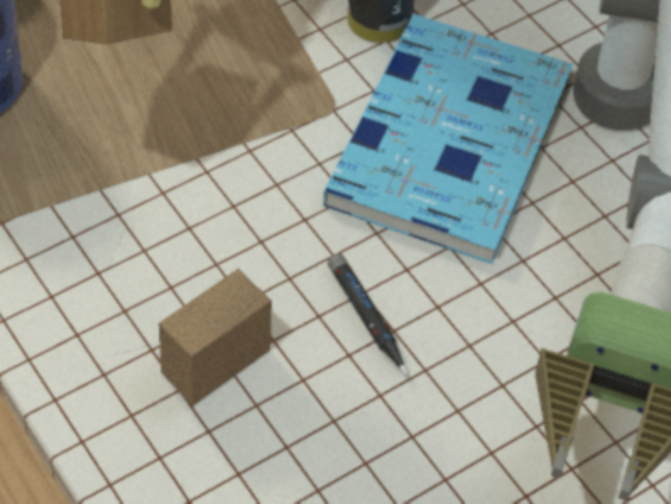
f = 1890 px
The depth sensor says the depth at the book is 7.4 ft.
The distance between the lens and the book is 7.4 ft.
